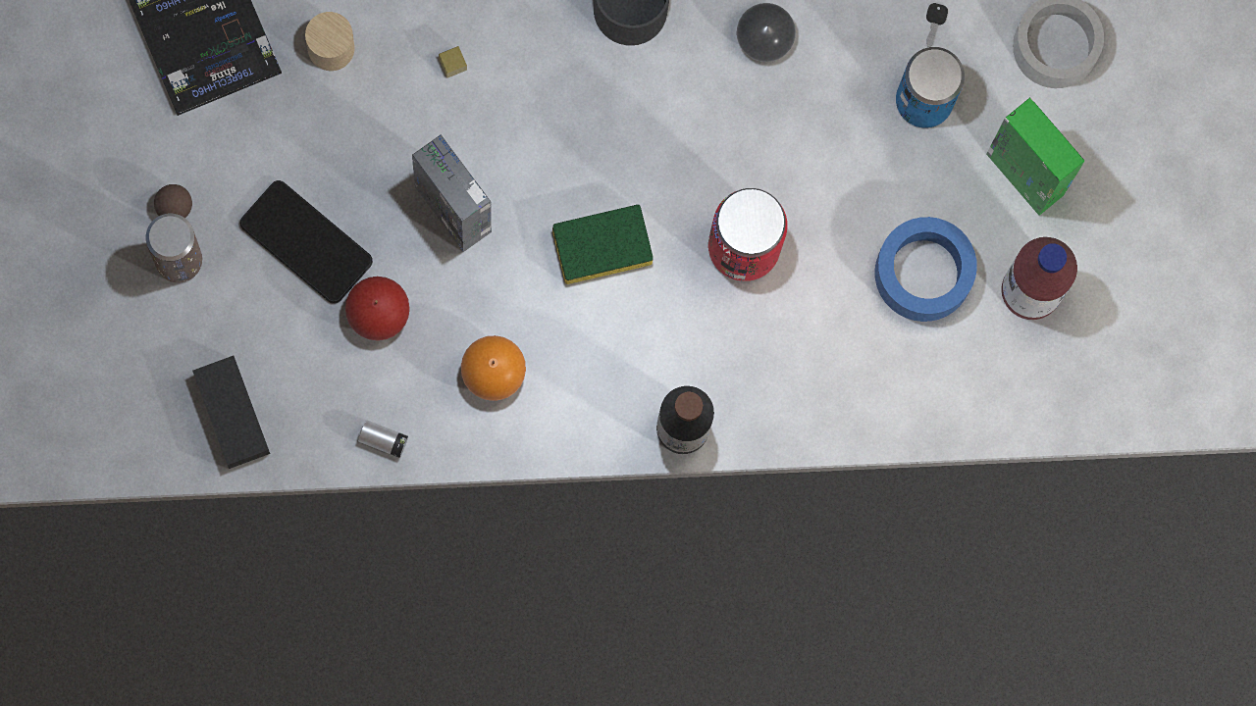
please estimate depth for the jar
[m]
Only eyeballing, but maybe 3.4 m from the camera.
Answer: The jar sits about 4.65 m away.
